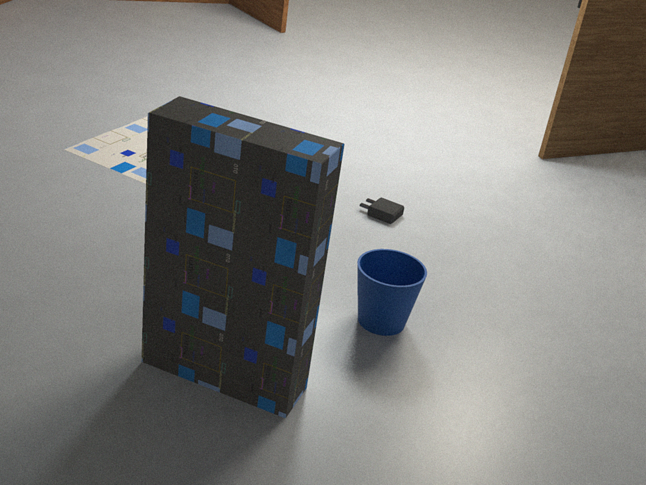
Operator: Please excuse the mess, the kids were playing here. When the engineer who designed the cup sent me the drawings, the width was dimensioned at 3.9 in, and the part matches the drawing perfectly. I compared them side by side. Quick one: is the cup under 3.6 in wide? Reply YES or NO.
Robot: NO
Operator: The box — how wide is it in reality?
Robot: The true width of the box is 9.7 in.
